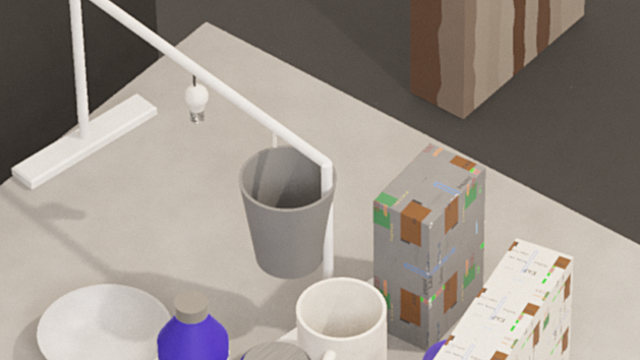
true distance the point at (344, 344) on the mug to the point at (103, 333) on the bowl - 0.9 feet
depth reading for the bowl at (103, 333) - 12.1 feet
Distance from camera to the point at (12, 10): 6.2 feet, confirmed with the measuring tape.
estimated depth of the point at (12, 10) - 6.2 feet
